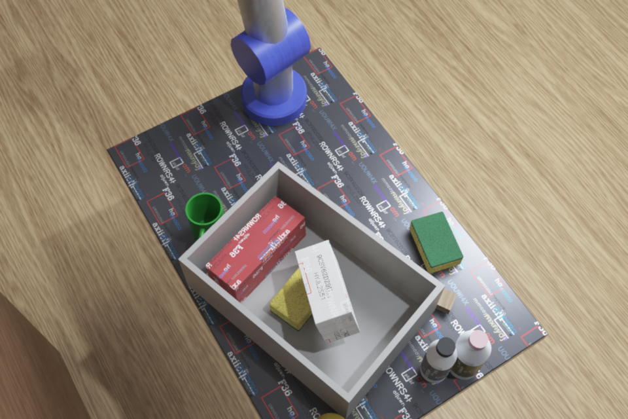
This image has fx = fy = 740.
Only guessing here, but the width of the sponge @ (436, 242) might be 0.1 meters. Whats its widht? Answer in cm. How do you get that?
Distance ~ 140.2 cm
Edges: (419, 249), (453, 234)
Size in pixels = sqrt((453 - 419)**2 + (249 - 234)**2) = 37 px
Physical size = distance * size in pixels / focal length = 140.2 * 37 / 740 = 7.0 cm
